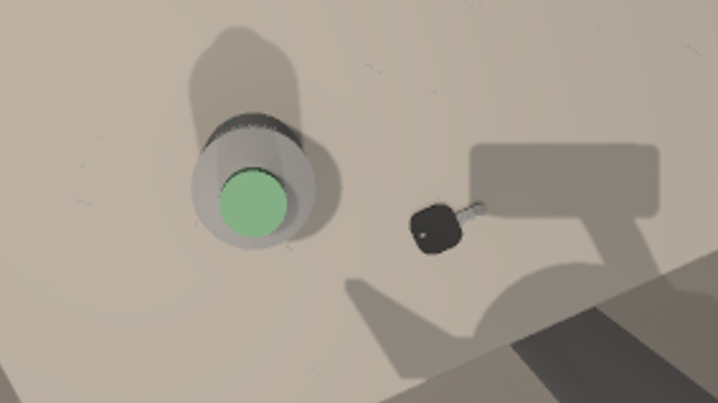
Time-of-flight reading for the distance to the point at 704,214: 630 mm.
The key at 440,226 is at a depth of 602 mm.
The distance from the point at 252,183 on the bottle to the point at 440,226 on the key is 211 mm.
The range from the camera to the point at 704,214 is 630 mm.
